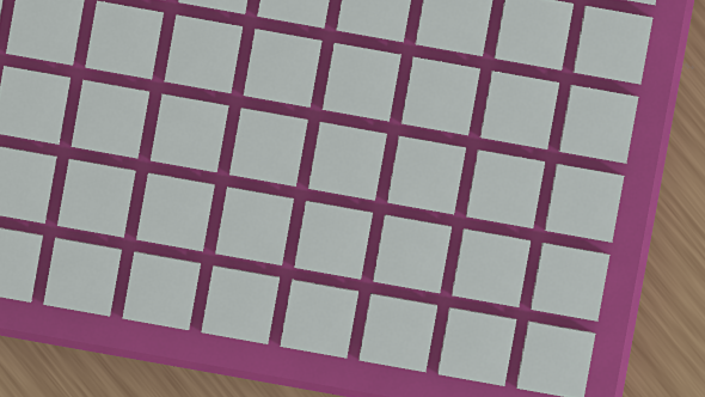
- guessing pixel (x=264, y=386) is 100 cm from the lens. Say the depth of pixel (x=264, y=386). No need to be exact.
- 104 cm
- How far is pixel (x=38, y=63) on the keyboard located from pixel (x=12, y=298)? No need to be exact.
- 6 cm
